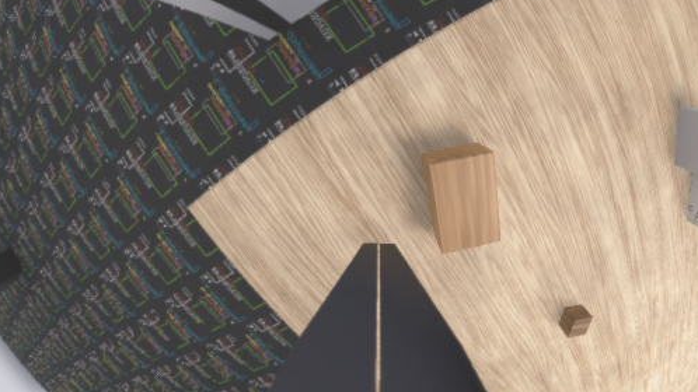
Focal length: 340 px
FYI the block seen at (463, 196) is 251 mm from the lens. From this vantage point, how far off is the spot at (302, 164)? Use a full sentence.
Seen from the camera, the spot at (302, 164) lies at a depth of 294 mm.
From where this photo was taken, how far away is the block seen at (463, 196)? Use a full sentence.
Along the camera's viewing axis, the block seen at (463, 196) is 251 mm out.
